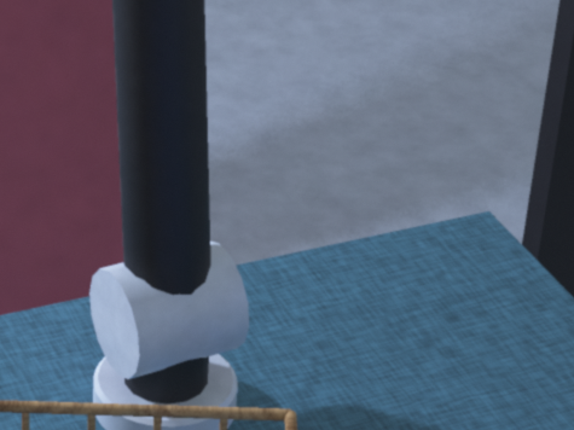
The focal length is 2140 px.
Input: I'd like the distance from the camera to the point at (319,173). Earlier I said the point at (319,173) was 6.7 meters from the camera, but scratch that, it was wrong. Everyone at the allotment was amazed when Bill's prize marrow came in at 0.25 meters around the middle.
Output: around 3.9 meters
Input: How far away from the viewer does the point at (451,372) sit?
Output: around 2.03 meters
